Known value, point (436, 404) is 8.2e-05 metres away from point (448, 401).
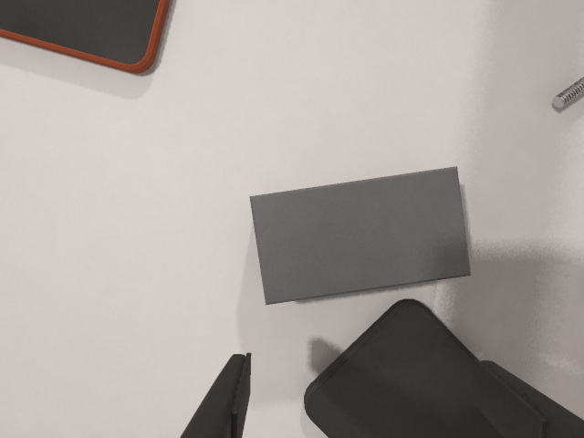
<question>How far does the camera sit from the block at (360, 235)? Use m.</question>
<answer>0.158 metres</answer>
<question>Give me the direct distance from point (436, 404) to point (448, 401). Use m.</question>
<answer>That 8.2e-05 metres doesn't fit this picture. I'd estimate 0.006 metres.</answer>
